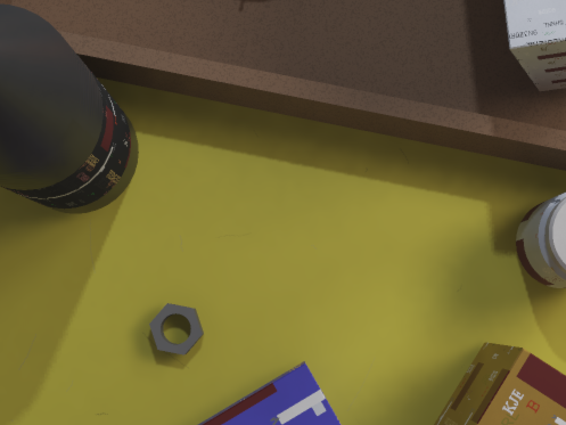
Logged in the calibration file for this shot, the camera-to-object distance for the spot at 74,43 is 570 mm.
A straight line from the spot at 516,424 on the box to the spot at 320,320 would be 140 mm long.
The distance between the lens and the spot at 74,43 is 570 mm.
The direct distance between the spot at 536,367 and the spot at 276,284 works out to 162 mm.
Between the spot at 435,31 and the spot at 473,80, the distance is 35 mm.
